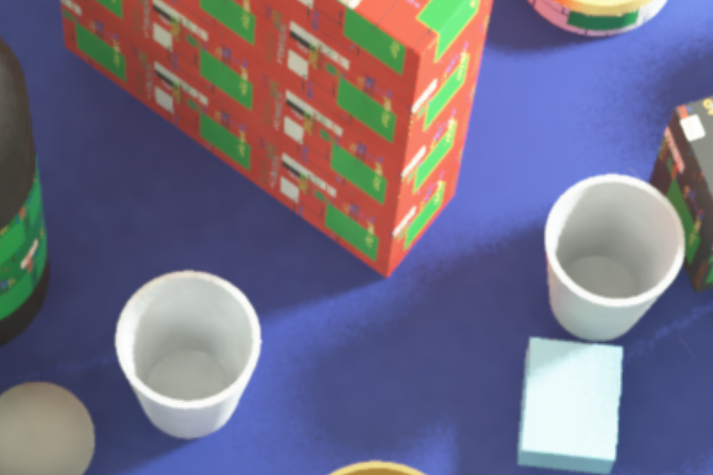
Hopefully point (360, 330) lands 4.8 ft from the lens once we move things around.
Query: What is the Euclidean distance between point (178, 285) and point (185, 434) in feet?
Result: 0.3
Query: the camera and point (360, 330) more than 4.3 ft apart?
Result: yep
